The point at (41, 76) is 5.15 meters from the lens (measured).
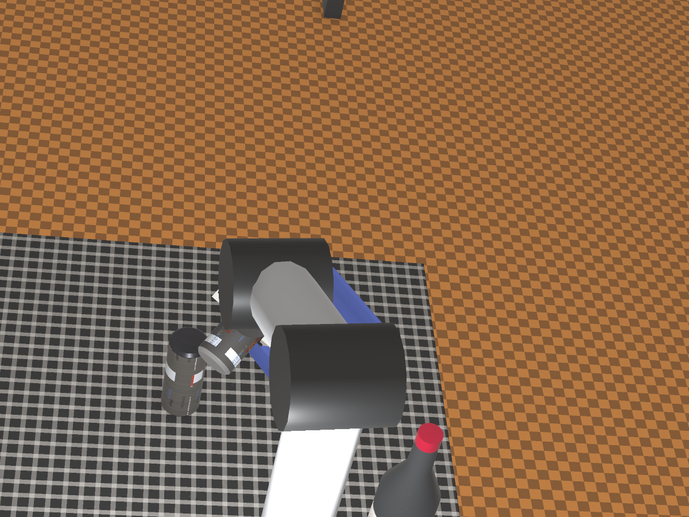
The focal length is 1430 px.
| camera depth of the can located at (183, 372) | 2.56 meters |
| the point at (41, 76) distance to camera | 5.15 meters |
